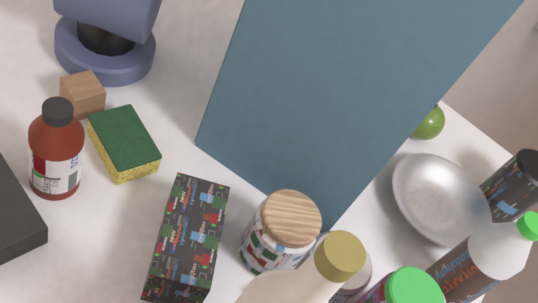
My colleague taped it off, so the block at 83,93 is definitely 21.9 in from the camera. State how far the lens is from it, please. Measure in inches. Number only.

21.9

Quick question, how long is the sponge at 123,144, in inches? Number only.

3.1

